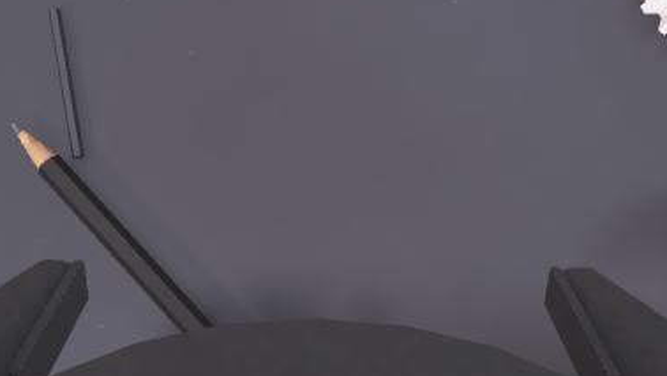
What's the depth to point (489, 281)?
around 247 mm

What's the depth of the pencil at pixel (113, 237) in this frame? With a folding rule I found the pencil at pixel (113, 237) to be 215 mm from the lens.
215 mm

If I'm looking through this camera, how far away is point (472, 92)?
around 238 mm

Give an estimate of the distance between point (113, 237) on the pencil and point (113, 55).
around 58 mm

